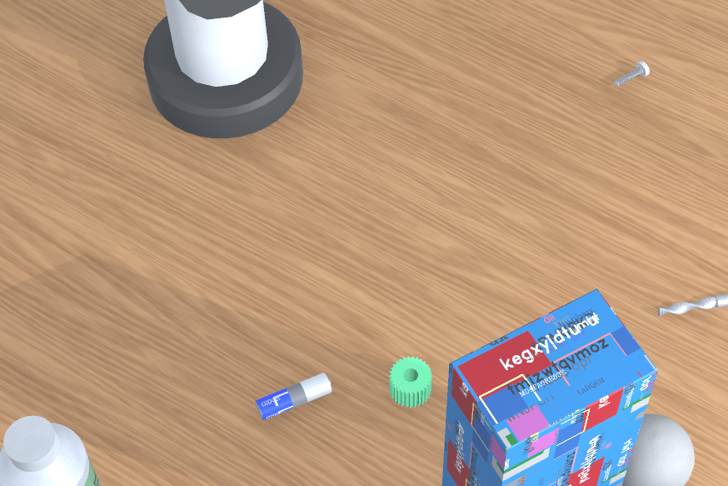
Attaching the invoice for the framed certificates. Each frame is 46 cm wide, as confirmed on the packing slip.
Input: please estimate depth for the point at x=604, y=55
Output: about 114.1 cm
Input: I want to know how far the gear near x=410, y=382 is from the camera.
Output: about 96.8 cm
